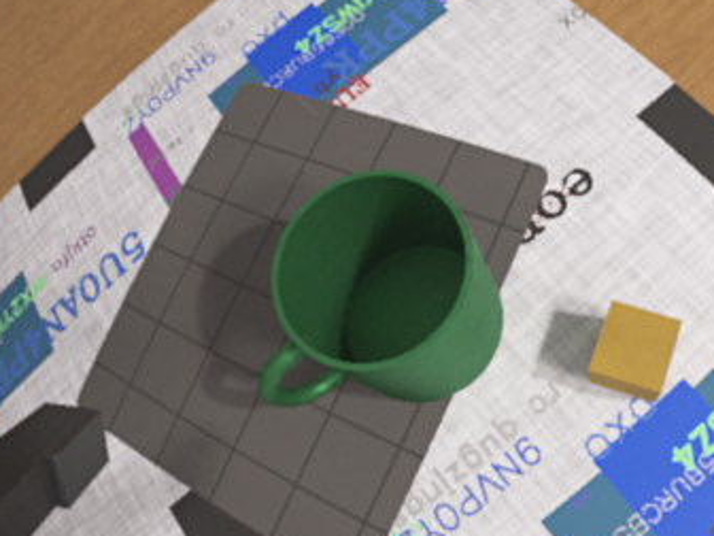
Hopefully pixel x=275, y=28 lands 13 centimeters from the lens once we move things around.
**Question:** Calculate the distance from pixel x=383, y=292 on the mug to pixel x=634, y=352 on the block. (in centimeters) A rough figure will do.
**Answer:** 14

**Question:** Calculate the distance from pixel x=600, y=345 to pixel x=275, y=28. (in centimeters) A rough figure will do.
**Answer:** 33

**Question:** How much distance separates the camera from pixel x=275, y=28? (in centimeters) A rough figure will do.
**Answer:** 49

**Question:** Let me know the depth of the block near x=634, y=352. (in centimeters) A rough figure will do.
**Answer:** 30

